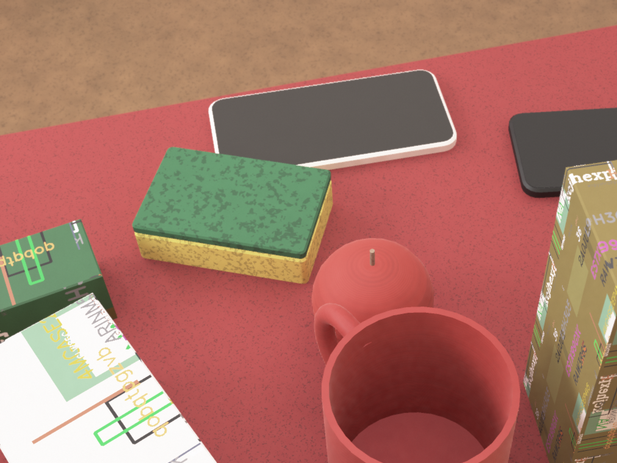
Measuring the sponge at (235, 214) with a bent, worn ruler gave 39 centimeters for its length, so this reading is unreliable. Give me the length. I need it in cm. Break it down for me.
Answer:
Depth ≈ 56.4 cm
Edge pixels: (144, 198), (325, 228)
Size in pixels = √((325 - 144)² + (228 - 198)²) = 183 px
Focal length ≈ 1010 px
Real size = depth × size in pixels / focal length = 56.4 × 183 / 1010 = 10.2 cm
